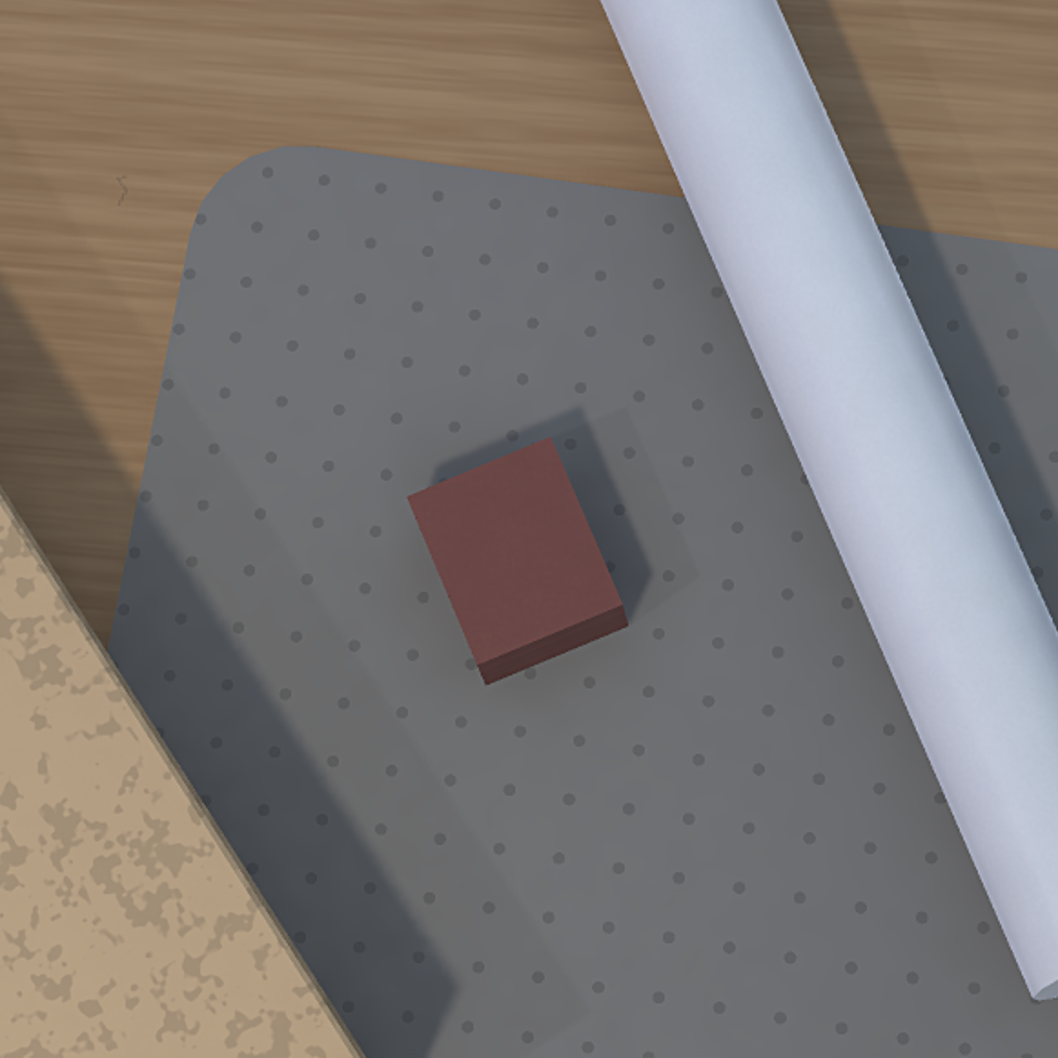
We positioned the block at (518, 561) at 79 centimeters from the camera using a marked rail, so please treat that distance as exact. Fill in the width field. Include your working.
Distance: about 79.0 cm (your figure)
Edges: (447, 590), (590, 530)
Apparent size = sqrt((590 - 447)^2 + (590 - 530)^2) = 155 px
Focal length: about 4930 px
True size = distance * apparent size / focal length = 79.0 * 155 / 4930 = 2.5 cm
